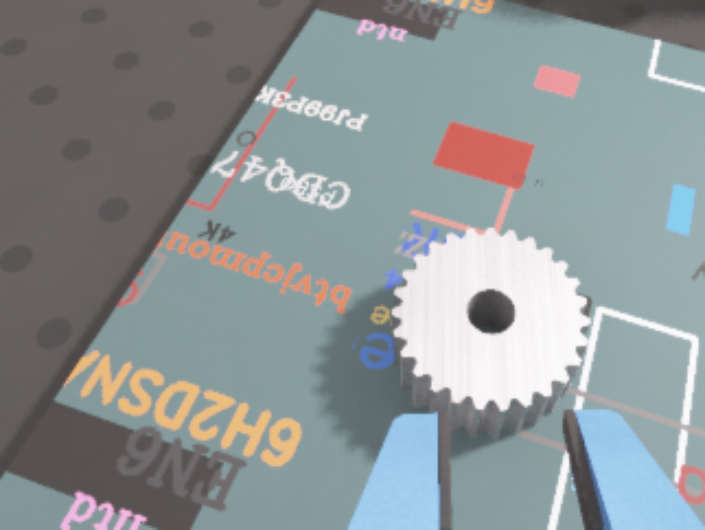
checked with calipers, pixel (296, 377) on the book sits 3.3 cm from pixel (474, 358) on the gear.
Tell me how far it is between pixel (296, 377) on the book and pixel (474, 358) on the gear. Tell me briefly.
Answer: Straight line: 3.3 cm.
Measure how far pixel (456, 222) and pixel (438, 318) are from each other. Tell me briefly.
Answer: It comes to 3.2 cm.
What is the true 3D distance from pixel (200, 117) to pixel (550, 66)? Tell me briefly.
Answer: Straight line: 8.3 cm.
